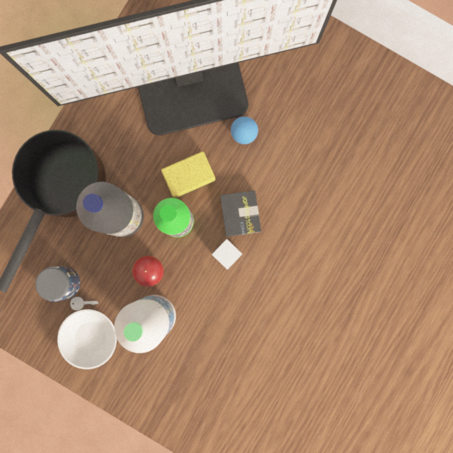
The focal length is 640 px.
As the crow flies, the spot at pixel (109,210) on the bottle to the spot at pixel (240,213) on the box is 33.3 centimetres.
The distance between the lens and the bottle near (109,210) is 107.9 centimetres.
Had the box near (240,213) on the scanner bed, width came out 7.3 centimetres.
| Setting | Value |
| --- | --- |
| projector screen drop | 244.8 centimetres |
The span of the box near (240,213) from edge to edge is 7.3 centimetres.
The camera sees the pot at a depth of 135.1 centimetres.
